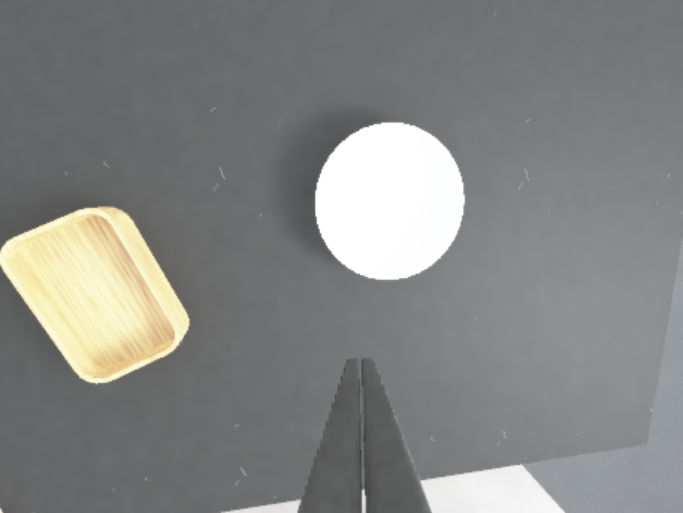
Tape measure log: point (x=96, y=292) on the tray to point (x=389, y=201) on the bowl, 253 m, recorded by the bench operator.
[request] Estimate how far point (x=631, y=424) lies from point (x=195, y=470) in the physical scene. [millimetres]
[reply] approx 490 millimetres
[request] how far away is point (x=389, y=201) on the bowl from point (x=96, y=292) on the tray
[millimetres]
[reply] That 253 m doesn't fit this picture. I'd estimate 253 millimetres.
